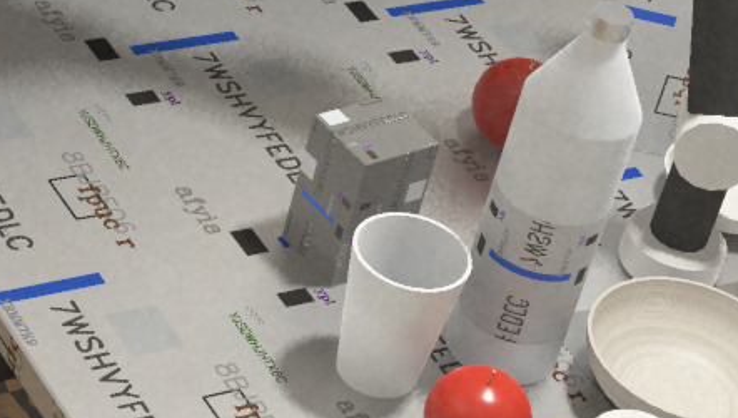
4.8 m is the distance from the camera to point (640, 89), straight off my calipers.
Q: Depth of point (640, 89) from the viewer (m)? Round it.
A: 4.8 m
